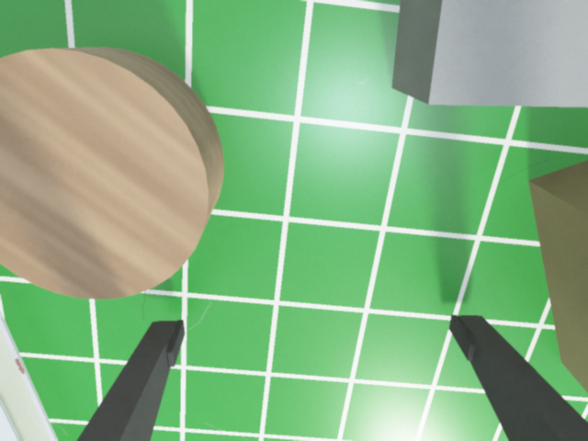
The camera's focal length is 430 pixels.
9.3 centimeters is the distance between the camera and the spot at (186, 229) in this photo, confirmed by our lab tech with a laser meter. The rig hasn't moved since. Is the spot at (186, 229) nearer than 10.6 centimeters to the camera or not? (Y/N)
Y
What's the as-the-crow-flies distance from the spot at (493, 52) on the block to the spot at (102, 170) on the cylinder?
7.7 centimeters
